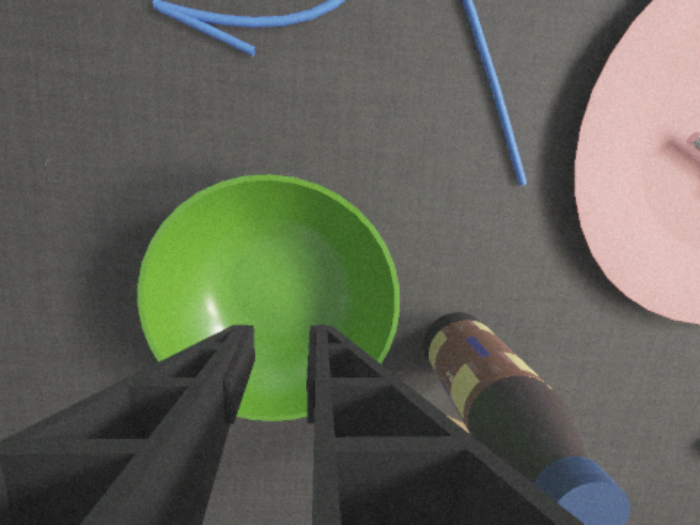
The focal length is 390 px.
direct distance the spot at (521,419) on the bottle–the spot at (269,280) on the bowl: 167 mm
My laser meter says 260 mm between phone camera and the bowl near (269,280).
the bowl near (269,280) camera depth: 260 mm
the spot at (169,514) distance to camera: 50 mm
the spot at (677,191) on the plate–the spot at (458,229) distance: 144 mm
